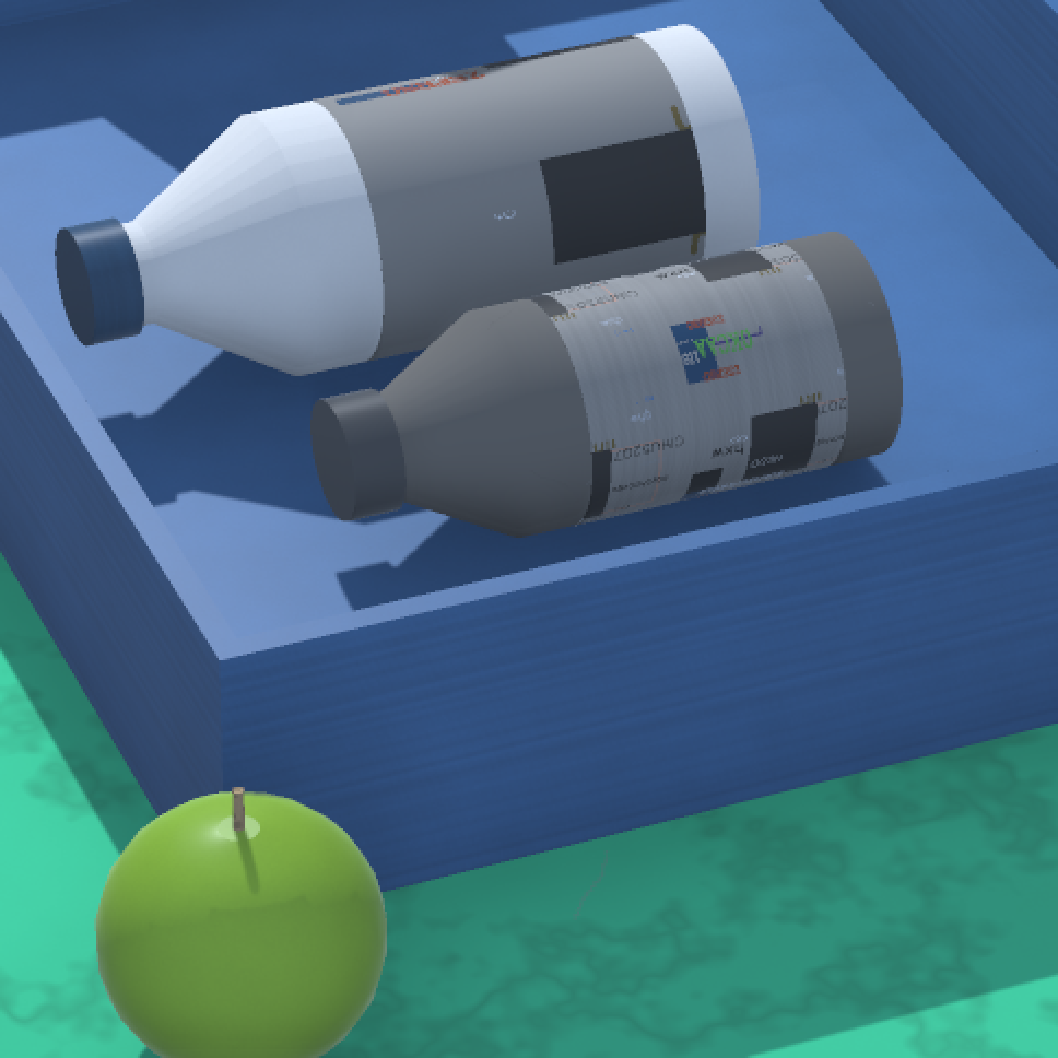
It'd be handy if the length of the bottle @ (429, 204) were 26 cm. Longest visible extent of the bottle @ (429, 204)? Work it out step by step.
Distance from the camera ≈ 159.7 cm
Edge pixels: (59, 290), (750, 143)
Span in the image = sqrt((750 - 59)^2 + (290 - 143)^2) = 706 px
Focal length ≈ 6390 px
Real span = distance from the camera * span in the image / focal length = 159.7 * 706 / 6390 = 17.6 cm
